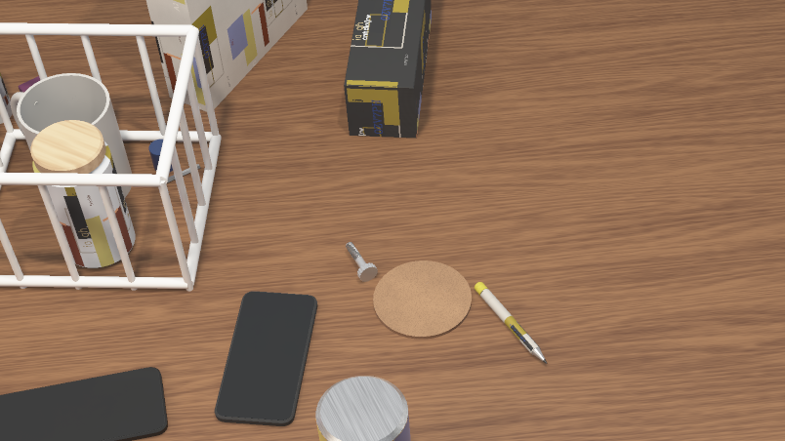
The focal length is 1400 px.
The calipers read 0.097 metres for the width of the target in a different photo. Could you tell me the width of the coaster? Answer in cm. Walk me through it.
Distance ~ 132.5 cm
Endpoints: (373, 300), (471, 300)
Size in the image = 471 - 373 = 98 px
Actual size = distance * size in the image / focal length = 132.5 * 98 / 1400 = 9.3 cm
